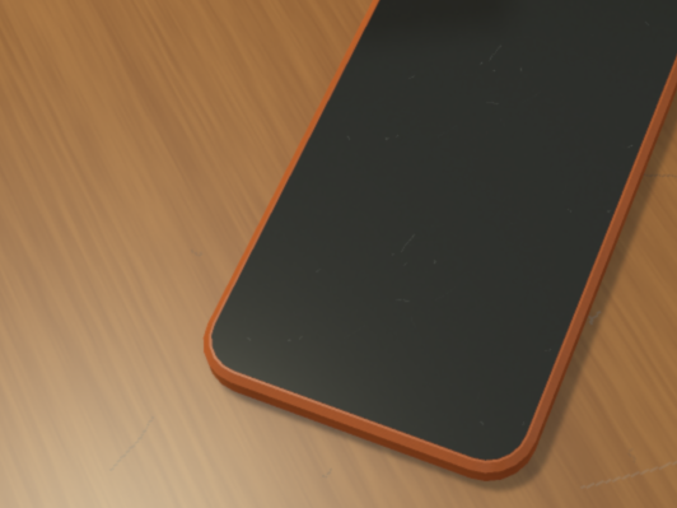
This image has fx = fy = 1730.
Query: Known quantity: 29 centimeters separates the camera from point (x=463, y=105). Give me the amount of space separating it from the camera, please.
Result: 29 centimeters
